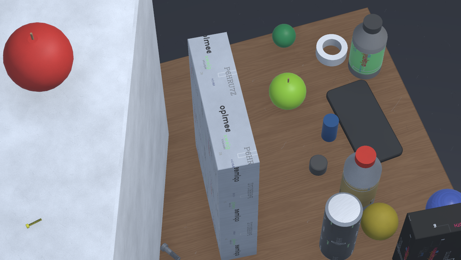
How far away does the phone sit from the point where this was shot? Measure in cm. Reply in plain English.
The z-distance from the camera to the phone is 165.5 cm.
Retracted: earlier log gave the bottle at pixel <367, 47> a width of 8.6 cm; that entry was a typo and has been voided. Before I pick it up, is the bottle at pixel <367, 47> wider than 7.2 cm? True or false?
False.
